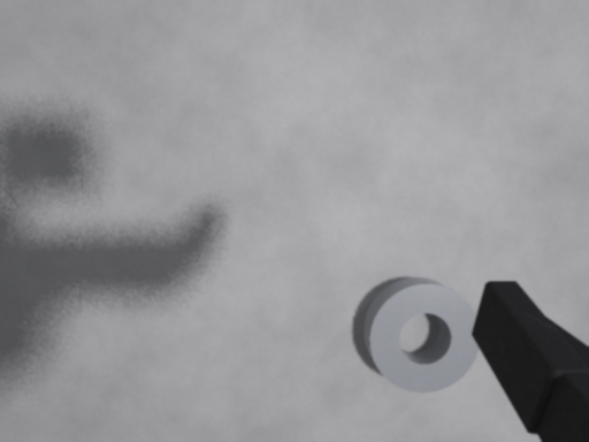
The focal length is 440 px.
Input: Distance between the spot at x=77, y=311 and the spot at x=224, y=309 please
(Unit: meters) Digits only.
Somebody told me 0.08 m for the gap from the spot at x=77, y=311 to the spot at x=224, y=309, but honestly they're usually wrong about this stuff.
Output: 0.092
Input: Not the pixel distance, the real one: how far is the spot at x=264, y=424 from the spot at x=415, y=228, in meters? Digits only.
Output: 0.161
